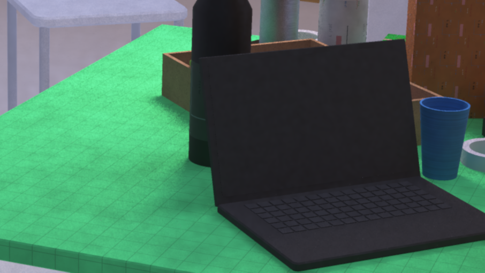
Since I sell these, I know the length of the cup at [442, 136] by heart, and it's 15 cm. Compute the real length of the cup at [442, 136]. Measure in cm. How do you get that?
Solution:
Real size ≈ 15.0 cm, as given
Answer: 15.0 cm
